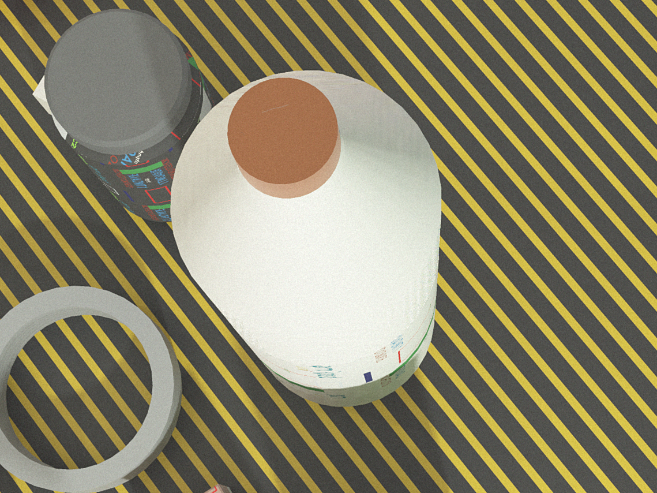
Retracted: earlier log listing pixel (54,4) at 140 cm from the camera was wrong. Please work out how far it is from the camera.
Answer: roughly 73 cm
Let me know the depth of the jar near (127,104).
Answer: roughly 58 cm
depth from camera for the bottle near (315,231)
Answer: roughly 42 cm
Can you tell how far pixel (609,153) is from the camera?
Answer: roughly 70 cm
